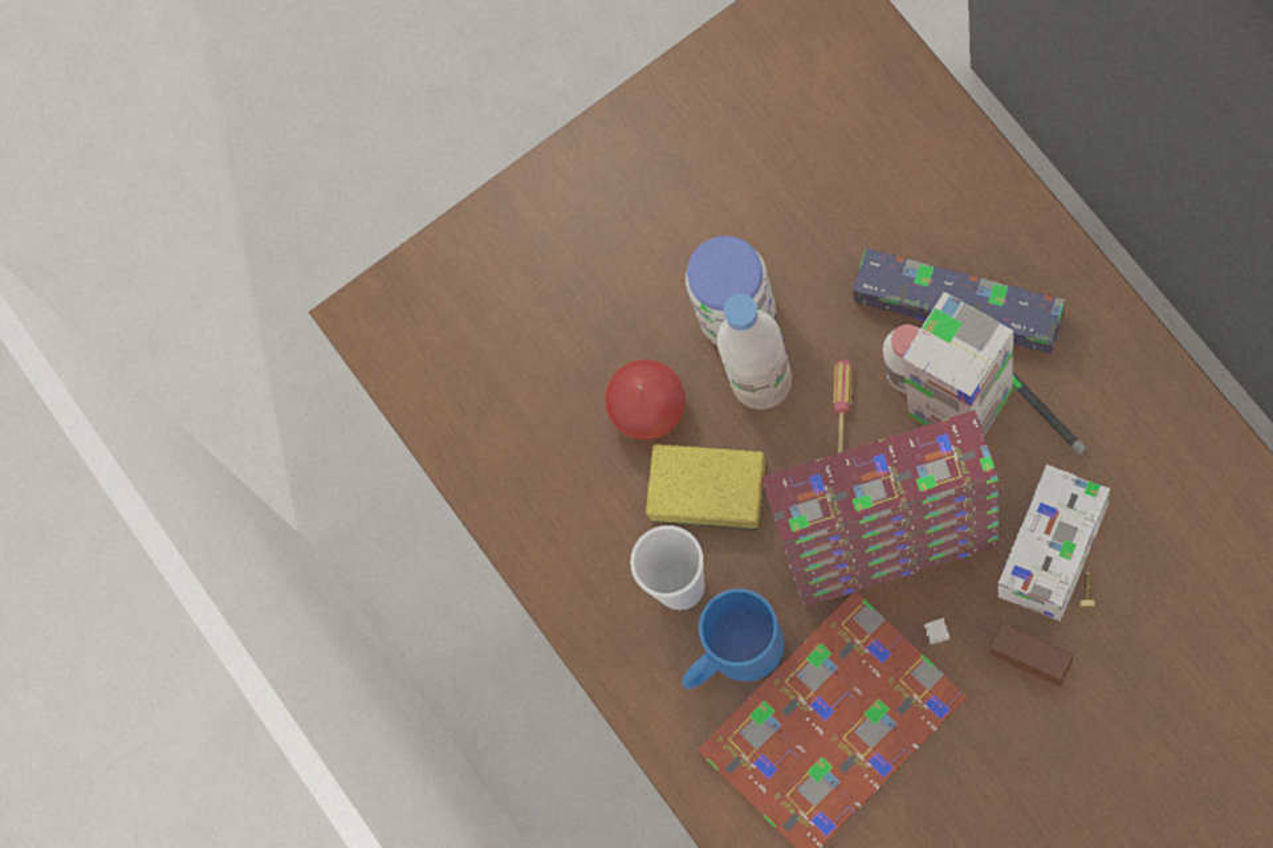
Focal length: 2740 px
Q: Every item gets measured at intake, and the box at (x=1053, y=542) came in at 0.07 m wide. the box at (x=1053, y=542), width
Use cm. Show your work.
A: Physical size ≈ 7.0 cm (from the question)
Answer: 7.0 cm
